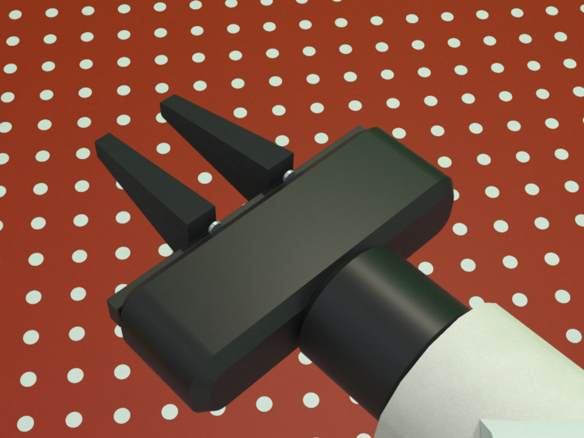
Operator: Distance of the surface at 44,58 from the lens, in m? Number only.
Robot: 1.408
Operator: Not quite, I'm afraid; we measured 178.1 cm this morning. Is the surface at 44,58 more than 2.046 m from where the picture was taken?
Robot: No.
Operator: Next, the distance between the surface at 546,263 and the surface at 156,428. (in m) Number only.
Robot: 0.688
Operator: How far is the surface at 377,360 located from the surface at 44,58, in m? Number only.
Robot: 1.561
